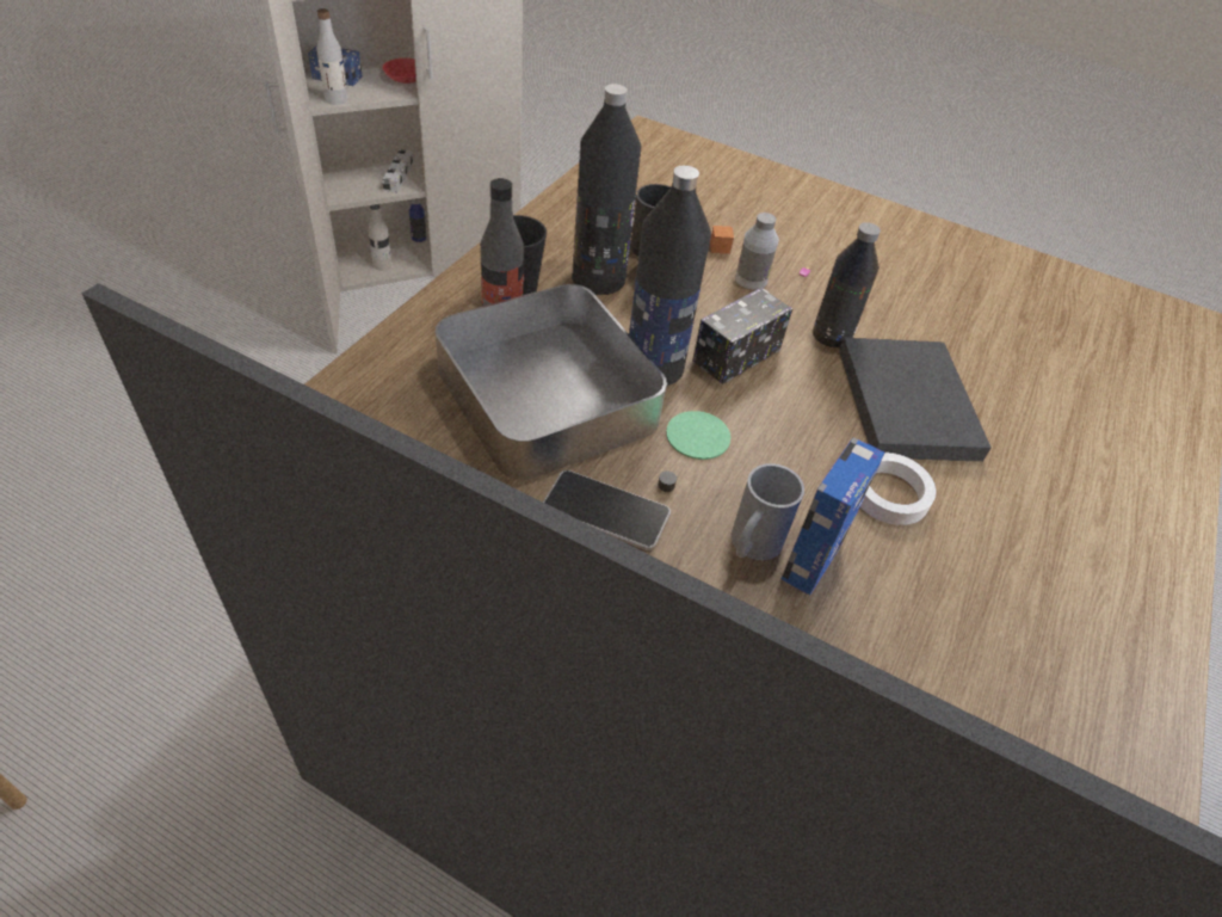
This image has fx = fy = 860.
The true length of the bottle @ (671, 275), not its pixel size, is 27 cm.
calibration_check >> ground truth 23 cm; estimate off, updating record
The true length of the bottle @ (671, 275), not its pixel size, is 23 cm.
